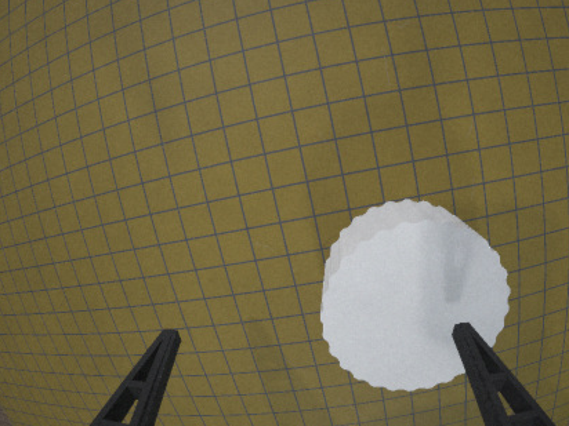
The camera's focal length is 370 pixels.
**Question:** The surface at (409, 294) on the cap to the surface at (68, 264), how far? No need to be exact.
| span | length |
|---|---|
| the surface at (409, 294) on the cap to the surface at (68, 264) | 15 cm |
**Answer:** Straight line: 15 cm.

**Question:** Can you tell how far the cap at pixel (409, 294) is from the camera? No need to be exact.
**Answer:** The camera is 11 cm from the cap at pixel (409, 294).

